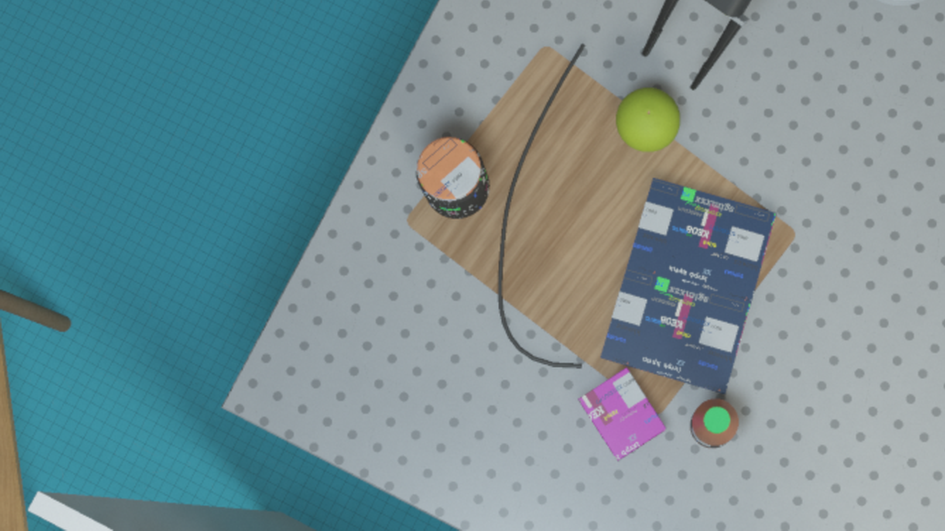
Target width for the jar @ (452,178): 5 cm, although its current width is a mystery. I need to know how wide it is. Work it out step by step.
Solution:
Depth: about 241.3 cm
Edge pixels: (423, 193), (482, 163)
Size in the image = sqrt((482 - 423)^2 + (193 - 163)^2) = 66 px
Focal length: about 2050 px
Actual size = depth * size in the image / focal length = 241.3 * 66 / 2050 = 7.8 cm
